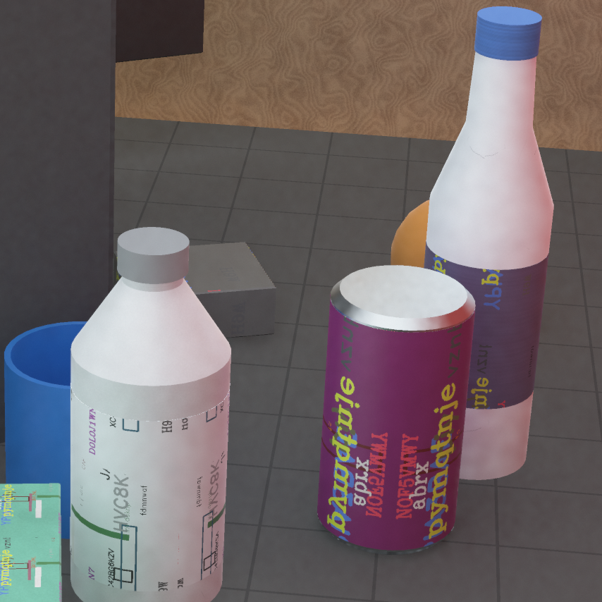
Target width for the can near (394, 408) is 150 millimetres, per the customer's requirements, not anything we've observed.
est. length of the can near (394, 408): 134 millimetres
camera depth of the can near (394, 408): 892 millimetres
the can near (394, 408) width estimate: 64 millimetres
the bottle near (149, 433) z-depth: 832 millimetres
